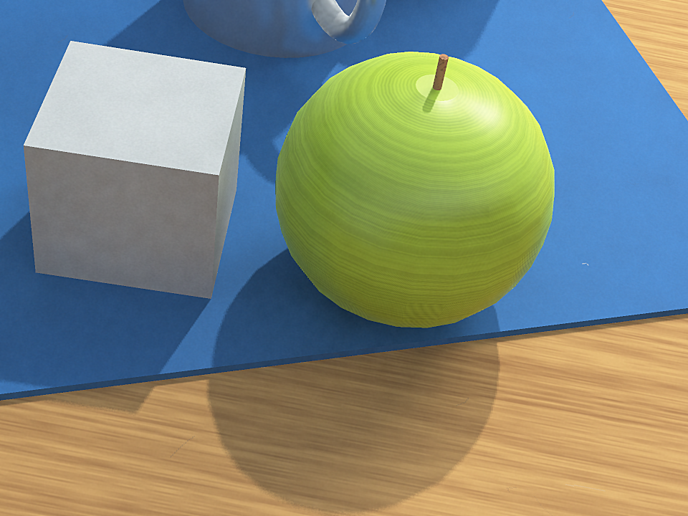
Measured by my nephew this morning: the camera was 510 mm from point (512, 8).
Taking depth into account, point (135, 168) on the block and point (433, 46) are 191 mm apart.
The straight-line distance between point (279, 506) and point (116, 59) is 149 mm.
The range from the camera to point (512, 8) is 510 mm.
